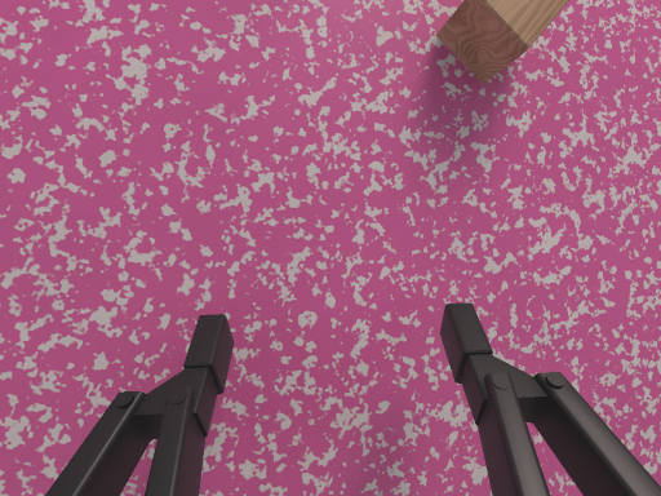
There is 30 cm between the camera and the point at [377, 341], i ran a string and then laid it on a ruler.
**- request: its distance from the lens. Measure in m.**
The camera is 0.3 m from the point at [377, 341].

